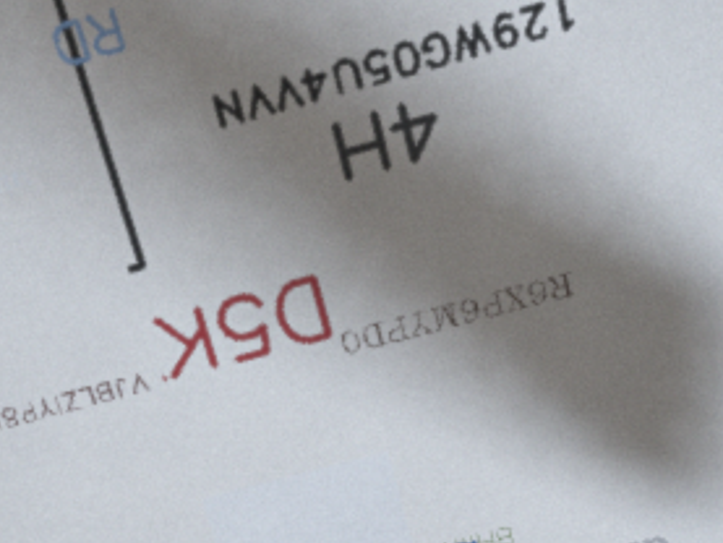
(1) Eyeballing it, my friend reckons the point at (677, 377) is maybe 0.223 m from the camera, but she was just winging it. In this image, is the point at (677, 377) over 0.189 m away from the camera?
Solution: no
